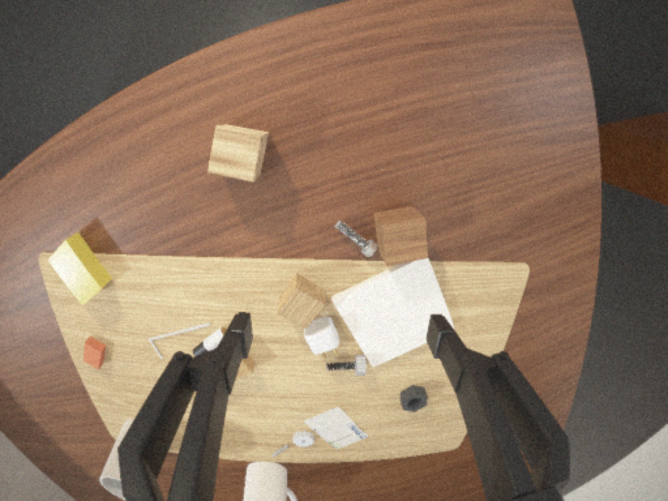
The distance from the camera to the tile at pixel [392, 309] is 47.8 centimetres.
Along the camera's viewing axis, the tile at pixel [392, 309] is 47.8 centimetres out.
